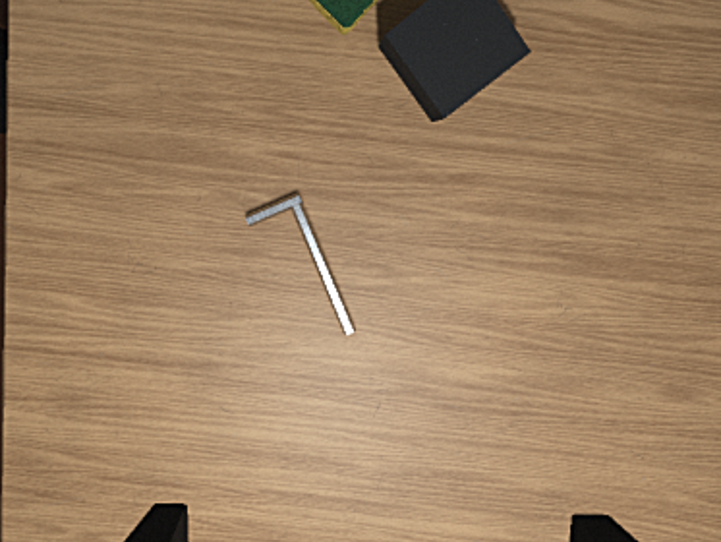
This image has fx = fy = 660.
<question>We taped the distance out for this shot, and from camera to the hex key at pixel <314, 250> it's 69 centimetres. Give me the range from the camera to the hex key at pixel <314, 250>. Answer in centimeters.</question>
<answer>69 centimetres</answer>
